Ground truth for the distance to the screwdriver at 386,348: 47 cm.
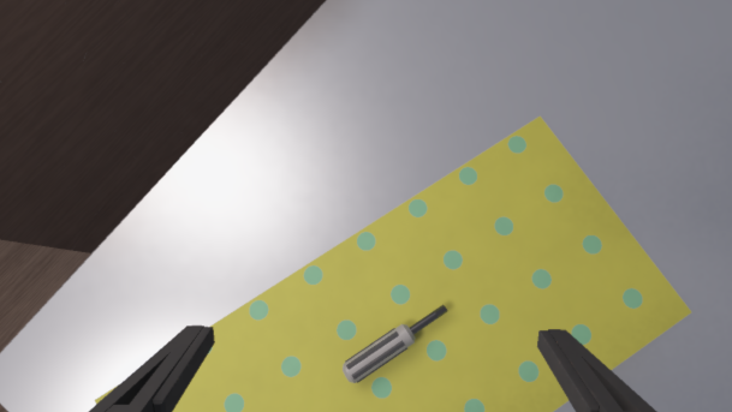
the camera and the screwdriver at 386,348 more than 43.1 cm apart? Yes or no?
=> Yes
